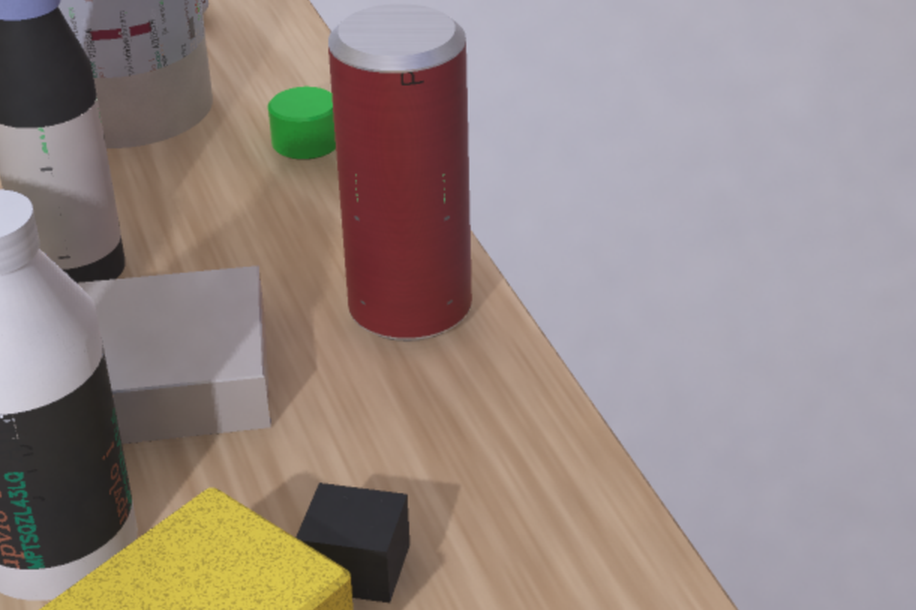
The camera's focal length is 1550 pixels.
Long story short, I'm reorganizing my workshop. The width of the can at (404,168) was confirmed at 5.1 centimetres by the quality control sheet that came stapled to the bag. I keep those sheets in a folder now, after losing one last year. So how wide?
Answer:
5.1 centimetres
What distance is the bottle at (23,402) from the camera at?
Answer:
47.8 centimetres
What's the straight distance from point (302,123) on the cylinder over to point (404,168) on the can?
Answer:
17.4 centimetres
